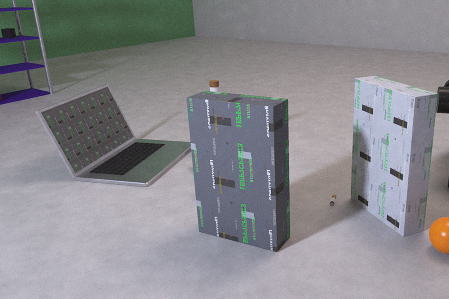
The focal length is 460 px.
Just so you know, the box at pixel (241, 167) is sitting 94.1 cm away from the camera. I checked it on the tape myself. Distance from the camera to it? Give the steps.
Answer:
Depth = 94.1 cm (given)
Answer: 94.1 cm
